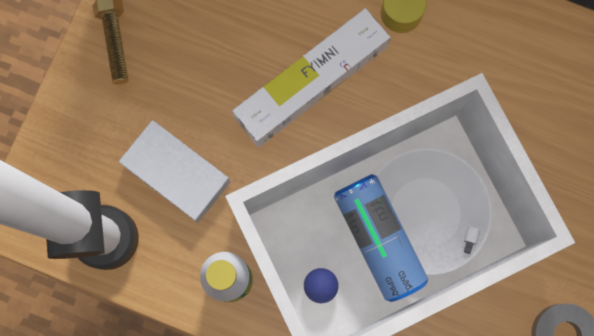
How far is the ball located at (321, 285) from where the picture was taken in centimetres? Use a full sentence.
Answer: The ball located at (321, 285) sits 91.3 cm from the camera.
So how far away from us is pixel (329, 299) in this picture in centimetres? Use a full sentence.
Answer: Measured from the camera, pixel (329, 299) is 92.1 cm away.
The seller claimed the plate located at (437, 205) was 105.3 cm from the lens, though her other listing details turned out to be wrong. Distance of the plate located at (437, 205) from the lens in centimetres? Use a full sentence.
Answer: The camera is separated from the plate located at (437, 205) by 96.5 cm.
